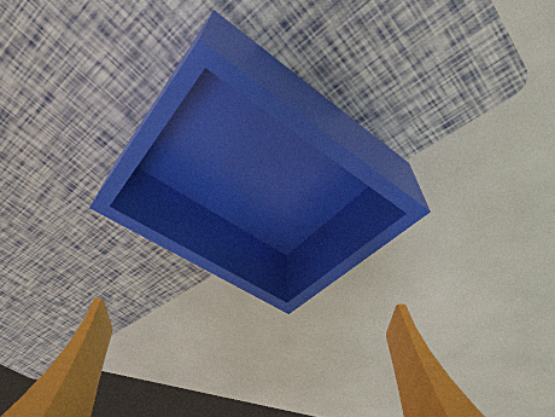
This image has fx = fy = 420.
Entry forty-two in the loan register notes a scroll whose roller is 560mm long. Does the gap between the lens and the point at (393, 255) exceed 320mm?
No
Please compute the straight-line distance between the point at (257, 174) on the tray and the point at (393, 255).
101mm
